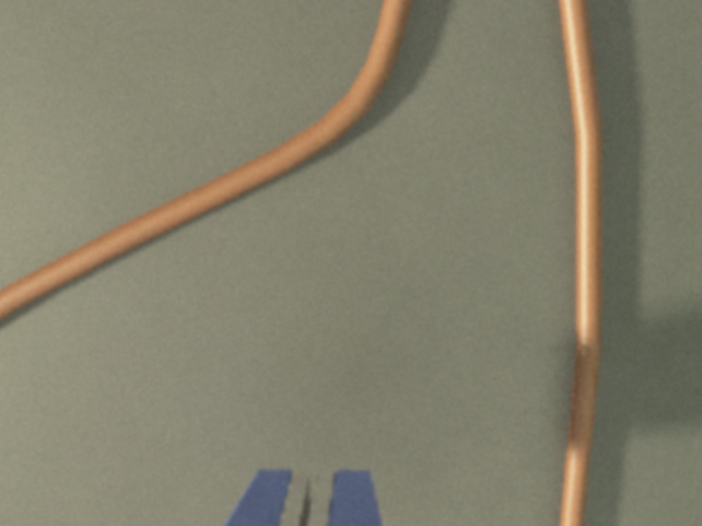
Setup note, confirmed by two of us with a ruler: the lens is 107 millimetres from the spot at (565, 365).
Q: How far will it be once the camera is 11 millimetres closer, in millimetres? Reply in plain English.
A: That would be 96 millimetres.
